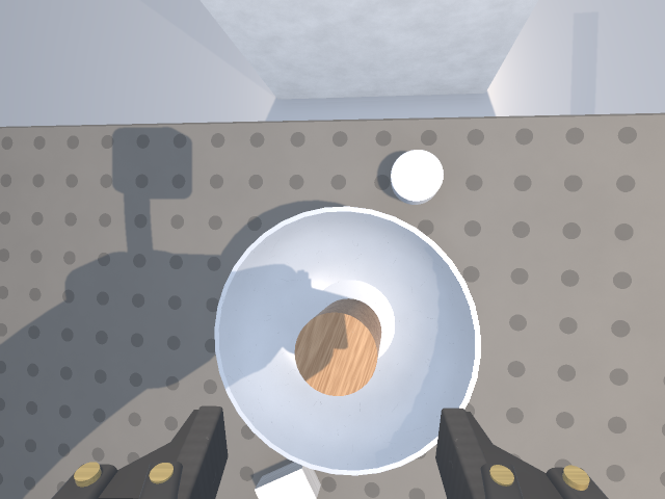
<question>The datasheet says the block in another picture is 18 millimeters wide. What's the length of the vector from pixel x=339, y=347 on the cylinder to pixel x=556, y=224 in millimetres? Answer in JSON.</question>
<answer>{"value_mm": 178}</answer>
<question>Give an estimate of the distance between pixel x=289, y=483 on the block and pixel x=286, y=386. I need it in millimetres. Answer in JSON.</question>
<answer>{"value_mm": 74}</answer>
